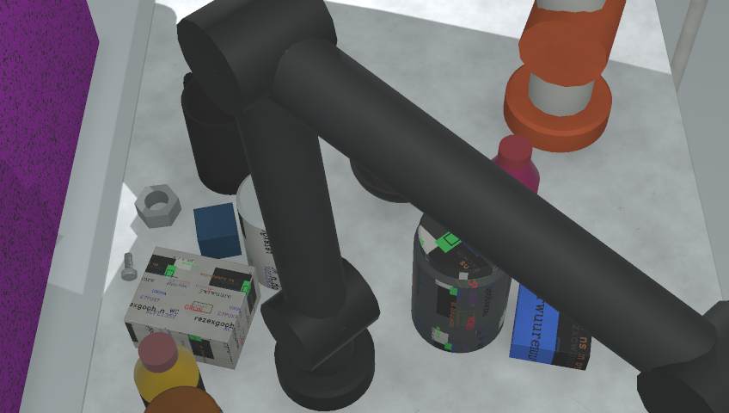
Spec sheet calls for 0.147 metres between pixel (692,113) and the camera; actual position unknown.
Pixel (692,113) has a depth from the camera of 2.085 metres.
